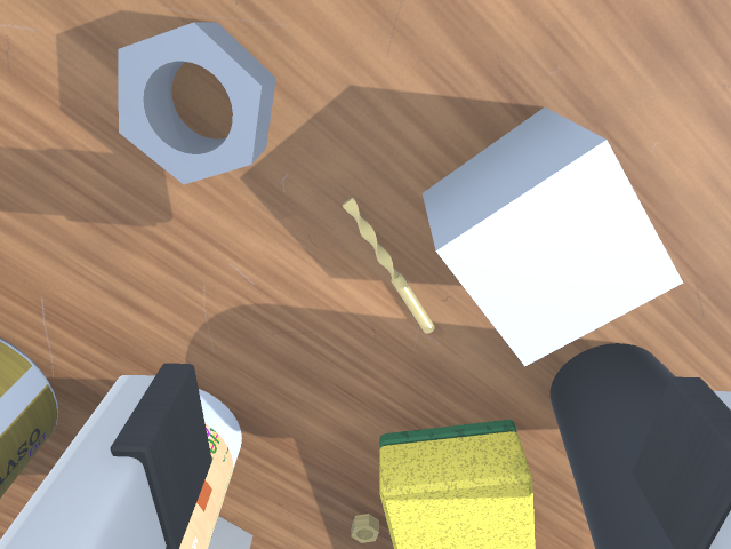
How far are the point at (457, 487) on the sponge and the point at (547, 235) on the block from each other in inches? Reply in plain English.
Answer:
Going straight from the point at (457, 487) on the sponge to the point at (547, 235) on the block covers 5 in.
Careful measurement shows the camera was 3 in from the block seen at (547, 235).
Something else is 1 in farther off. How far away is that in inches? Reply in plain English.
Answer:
It works out to 4 in.
